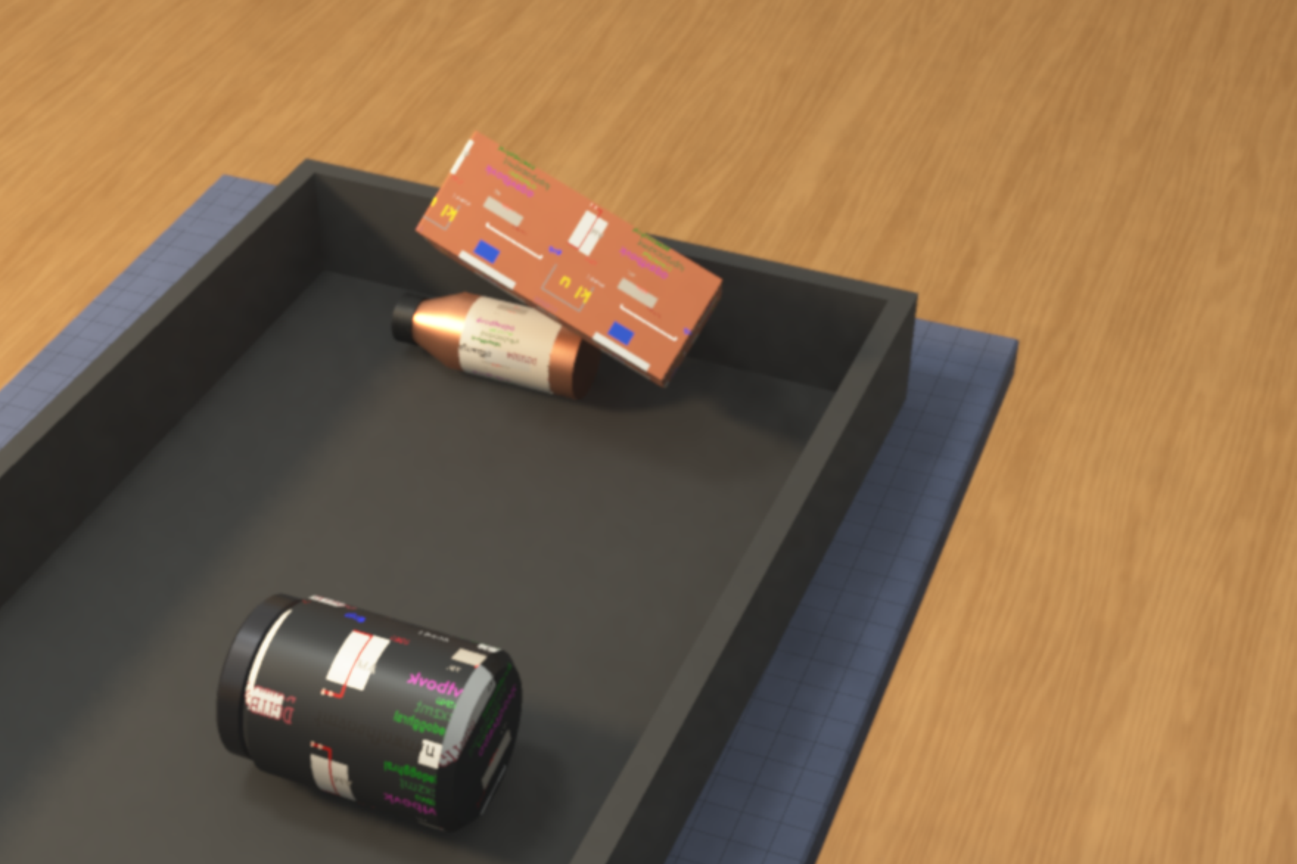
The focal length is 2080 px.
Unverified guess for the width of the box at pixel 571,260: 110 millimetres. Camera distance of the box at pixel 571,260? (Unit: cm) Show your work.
True size ≈ 6.4 cm
Opposite edges: (539, 310), (602, 207)
Apparent size = sqrt((602 - 539)^2 + (310 - 207)^2) = 121 px
Depth = focal length * true size / apparent size = 2080 * 6.4 / 121 = 110.0 cm
